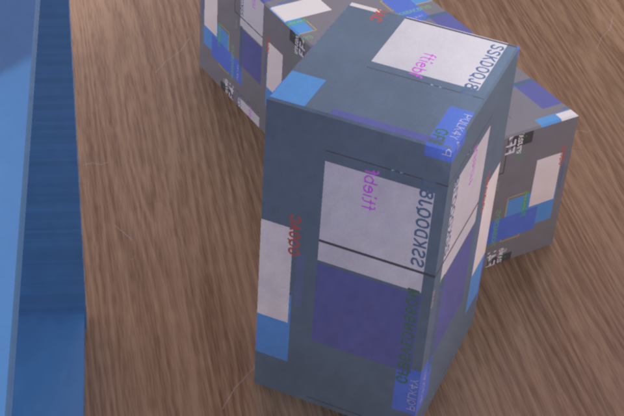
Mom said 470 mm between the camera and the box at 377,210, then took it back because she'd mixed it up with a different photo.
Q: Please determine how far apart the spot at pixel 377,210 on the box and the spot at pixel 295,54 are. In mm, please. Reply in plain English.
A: Looks like 172 mm.
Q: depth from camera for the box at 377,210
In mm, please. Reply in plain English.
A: Roughly 464 mm from the viewpoint.
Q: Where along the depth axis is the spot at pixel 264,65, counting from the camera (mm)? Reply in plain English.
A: It's roughly 649 mm from the lens.
